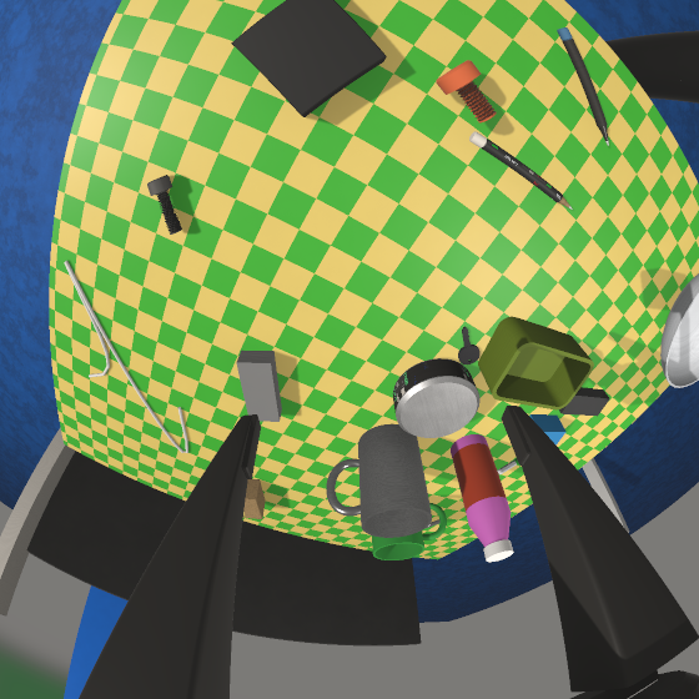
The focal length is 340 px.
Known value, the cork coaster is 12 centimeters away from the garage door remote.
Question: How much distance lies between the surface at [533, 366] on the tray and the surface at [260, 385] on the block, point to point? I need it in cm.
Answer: Estimated: 28.3 centimeters.

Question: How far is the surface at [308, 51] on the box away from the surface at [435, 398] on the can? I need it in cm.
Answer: Estimated: 29.8 centimeters.

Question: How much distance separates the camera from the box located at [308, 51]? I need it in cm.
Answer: Estimated at 15.9 centimeters.

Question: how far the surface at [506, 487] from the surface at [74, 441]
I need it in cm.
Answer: That's roughly 70.2 centimeters.

